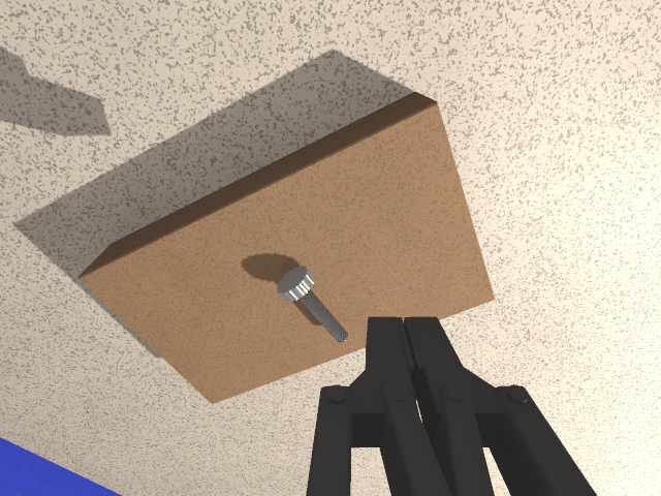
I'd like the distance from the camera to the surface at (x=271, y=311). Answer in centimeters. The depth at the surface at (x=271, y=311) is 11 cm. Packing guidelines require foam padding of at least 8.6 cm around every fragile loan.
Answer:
11 cm, as you mentioned.
